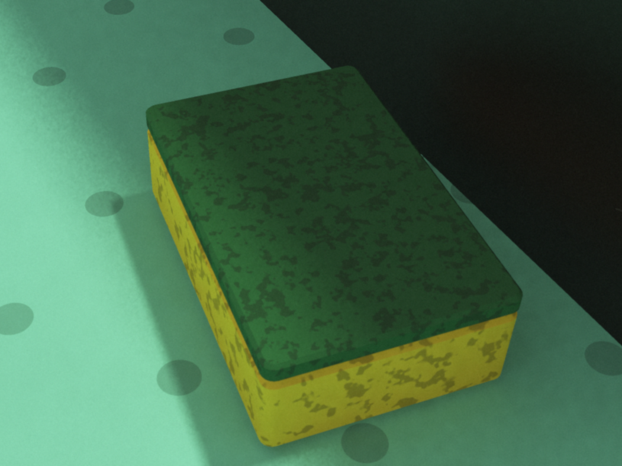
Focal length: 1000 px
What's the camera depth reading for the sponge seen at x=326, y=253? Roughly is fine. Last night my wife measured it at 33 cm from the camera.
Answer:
33 cm
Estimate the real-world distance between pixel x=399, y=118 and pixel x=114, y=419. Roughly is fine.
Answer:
roughly 19 cm
